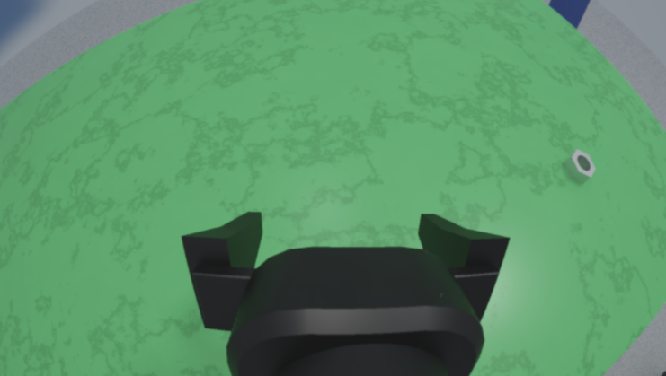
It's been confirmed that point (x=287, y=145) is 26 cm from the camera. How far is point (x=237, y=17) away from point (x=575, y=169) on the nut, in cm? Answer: 45.2
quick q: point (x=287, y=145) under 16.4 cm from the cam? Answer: no
